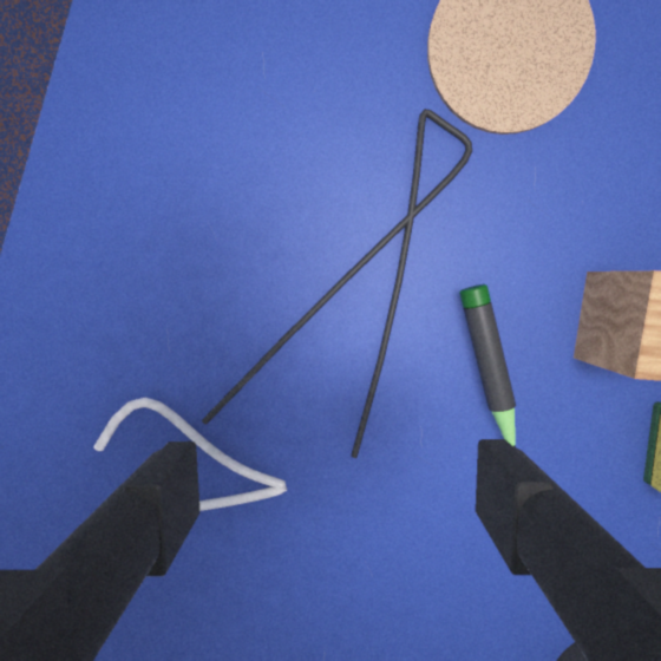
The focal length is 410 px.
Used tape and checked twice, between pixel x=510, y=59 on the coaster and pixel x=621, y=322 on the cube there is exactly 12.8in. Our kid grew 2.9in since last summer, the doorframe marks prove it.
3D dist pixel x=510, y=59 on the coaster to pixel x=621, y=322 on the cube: 12.8in
